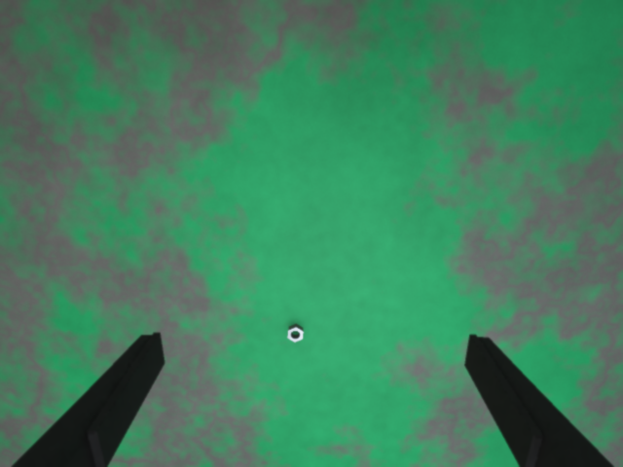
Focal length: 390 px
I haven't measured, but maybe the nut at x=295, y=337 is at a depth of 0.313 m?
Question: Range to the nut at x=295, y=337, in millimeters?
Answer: The camera is 257 millimetres from the nut at x=295, y=337.

